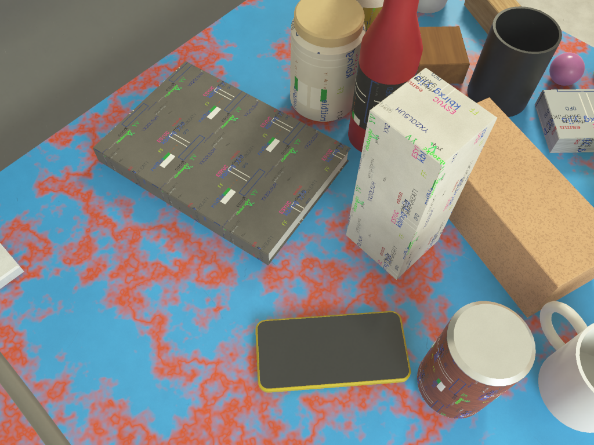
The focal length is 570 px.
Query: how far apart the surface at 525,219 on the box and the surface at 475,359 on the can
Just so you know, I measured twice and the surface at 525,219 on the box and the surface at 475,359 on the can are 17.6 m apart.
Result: Roughly 17.6 cm. The 17.6 m figure must have the wrong number or unit.
